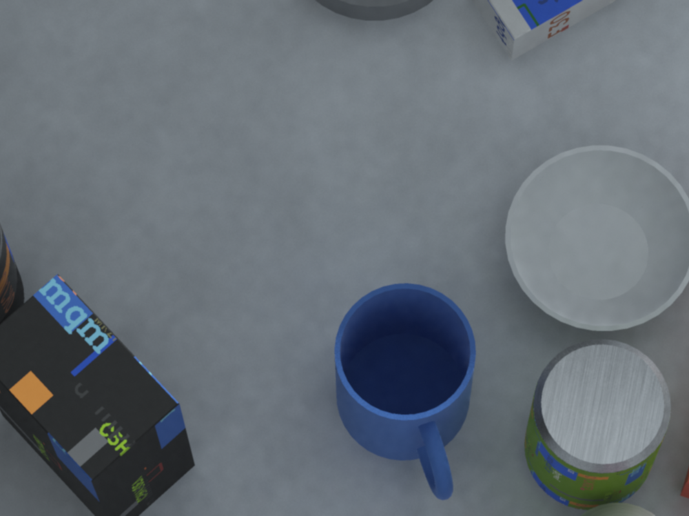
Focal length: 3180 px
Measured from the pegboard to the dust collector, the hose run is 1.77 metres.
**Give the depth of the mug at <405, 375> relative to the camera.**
1.82 metres

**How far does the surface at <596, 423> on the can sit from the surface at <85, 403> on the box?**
0.27 metres

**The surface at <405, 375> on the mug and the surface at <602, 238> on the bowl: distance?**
0.14 metres

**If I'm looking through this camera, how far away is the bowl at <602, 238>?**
1.84 metres

